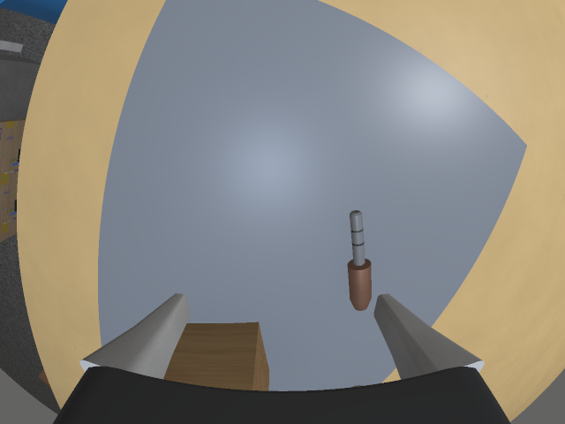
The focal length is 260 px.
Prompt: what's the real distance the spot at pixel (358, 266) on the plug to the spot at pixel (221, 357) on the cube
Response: 9.1 centimeters

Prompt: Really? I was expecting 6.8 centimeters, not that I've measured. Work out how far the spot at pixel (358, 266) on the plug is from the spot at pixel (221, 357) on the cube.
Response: 9.1 centimeters

